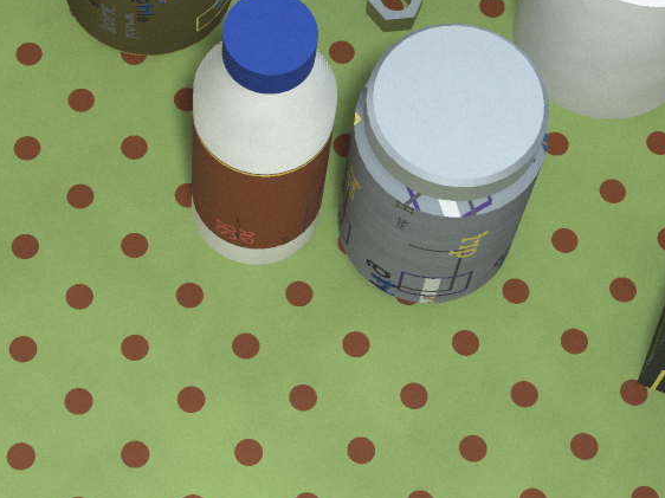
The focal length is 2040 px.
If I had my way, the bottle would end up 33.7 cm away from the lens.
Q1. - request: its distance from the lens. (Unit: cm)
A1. 66 cm from the camera.

